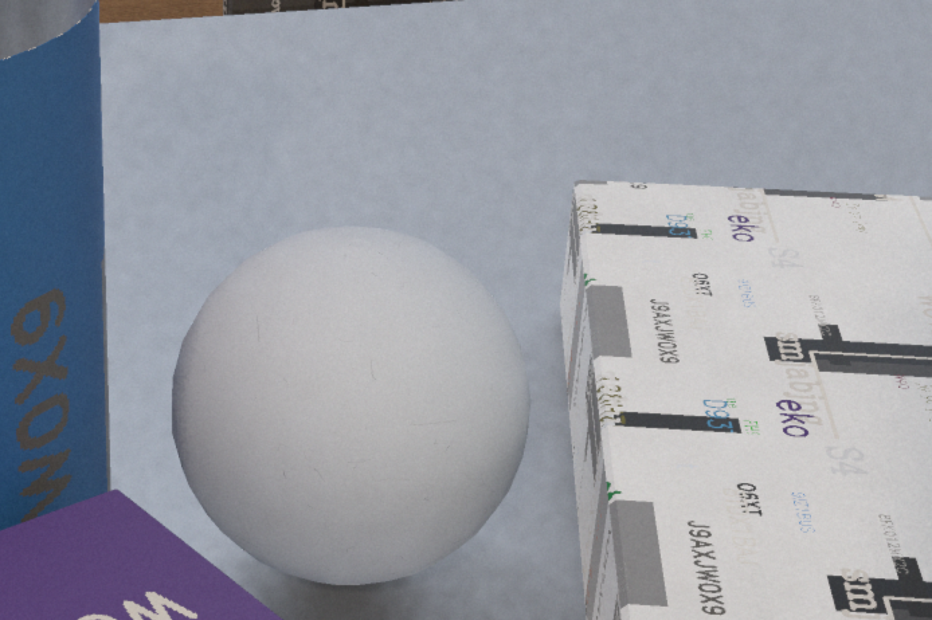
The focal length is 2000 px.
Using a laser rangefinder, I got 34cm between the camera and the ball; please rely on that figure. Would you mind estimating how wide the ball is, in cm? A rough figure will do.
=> 6
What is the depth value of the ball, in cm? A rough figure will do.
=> 34
